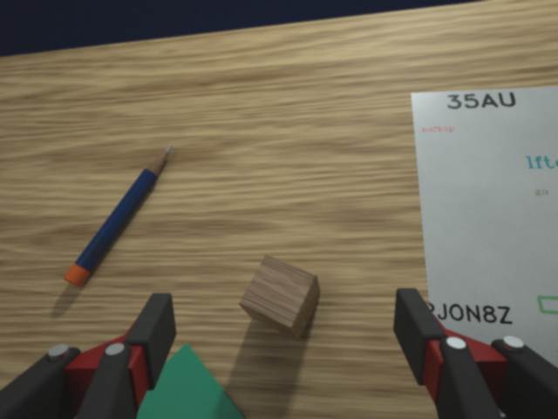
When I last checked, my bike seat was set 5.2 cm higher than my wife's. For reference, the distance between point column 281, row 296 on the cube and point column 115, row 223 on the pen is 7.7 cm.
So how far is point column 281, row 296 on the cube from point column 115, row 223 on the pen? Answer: 7.7 cm.
